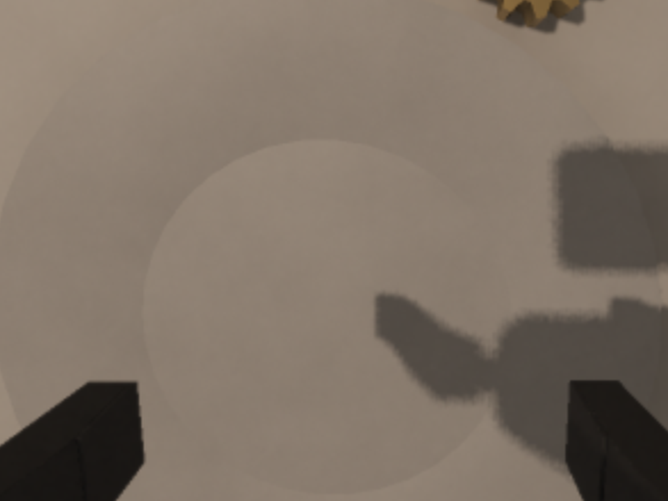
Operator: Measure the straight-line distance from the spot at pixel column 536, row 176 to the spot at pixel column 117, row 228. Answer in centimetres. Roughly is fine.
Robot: Approx. 16 centimetres.
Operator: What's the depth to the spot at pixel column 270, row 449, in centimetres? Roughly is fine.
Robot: Approx. 26 centimetres.
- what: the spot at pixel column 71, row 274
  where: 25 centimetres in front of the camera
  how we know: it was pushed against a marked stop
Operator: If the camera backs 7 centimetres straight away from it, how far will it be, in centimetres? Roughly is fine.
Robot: 32 centimetres.
